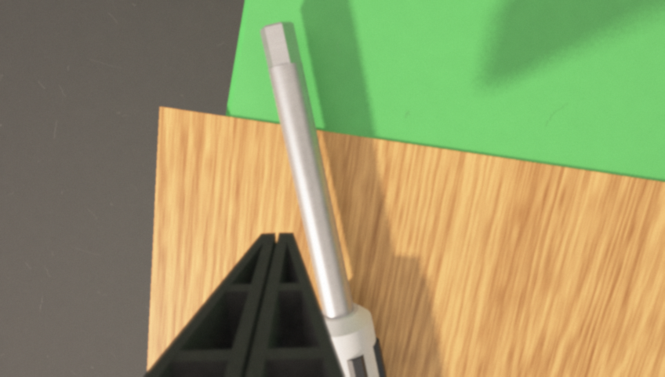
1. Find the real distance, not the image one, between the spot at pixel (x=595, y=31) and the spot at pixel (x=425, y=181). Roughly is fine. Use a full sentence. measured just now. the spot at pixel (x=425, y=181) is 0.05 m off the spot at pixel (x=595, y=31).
Measured in 3D, the distance from the spot at pixel (x=595, y=31) to the spot at pixel (x=425, y=181) is 0.05 m.
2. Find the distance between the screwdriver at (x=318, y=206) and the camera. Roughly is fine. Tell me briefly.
The depth of the screwdriver at (x=318, y=206) is 0.11 m.
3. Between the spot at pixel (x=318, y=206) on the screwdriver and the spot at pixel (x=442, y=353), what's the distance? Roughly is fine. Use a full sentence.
Measured in 3D, the distance from the spot at pixel (x=318, y=206) on the screwdriver to the spot at pixel (x=442, y=353) is 0.05 m.
